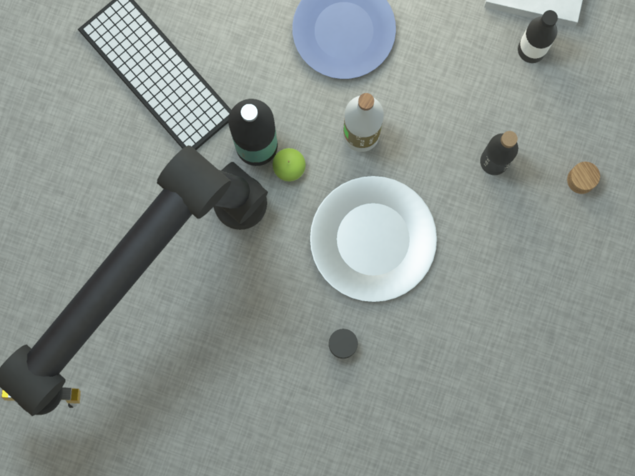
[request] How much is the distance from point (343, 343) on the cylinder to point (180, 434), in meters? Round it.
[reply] around 0.4 meters
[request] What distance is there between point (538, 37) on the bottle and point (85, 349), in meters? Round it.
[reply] around 1.1 meters
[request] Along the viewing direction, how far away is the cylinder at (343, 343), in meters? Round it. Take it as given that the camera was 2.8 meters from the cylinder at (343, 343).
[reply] 2.8 meters
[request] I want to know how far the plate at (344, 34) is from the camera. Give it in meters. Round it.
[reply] around 2.9 meters
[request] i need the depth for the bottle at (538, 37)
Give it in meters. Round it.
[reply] around 2.8 meters
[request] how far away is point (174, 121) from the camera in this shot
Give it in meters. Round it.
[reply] around 2.9 meters
